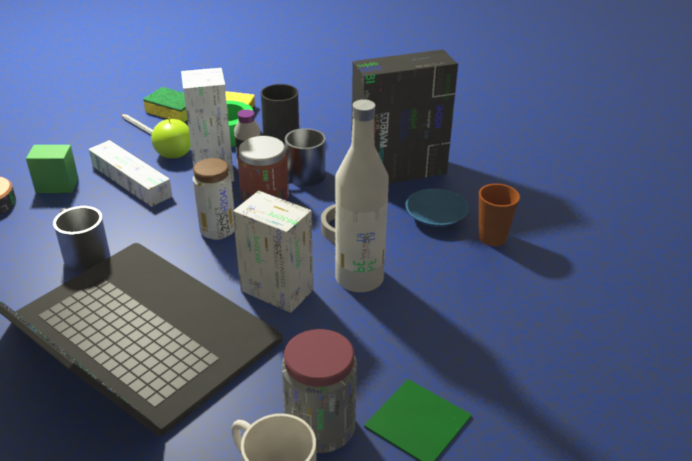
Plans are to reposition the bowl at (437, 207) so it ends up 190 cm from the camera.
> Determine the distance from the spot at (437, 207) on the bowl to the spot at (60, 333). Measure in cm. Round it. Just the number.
65
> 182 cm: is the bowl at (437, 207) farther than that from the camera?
no
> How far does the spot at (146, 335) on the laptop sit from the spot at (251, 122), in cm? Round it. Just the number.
49
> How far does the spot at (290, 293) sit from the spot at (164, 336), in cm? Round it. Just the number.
19
